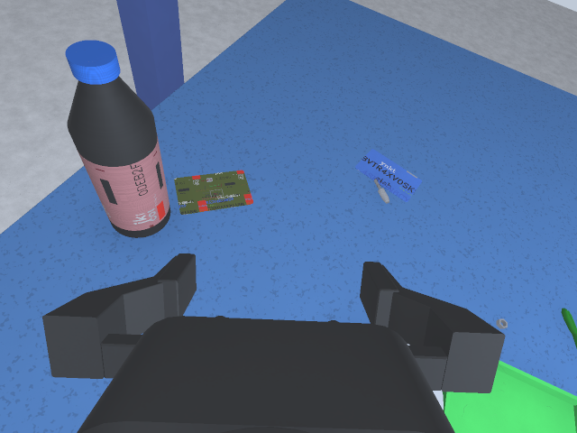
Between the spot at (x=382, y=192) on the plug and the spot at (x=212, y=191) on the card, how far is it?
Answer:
220 millimetres
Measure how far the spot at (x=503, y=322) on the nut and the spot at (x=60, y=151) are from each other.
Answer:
1530 millimetres
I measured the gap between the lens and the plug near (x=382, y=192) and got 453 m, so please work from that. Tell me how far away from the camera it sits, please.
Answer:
That 453 m doesn't fit this picture. I'd estimate 453 millimetres.
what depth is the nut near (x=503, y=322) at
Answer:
385 millimetres
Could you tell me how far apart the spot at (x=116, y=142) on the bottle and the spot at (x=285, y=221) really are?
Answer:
207 millimetres
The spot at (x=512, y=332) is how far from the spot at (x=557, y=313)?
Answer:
75 millimetres
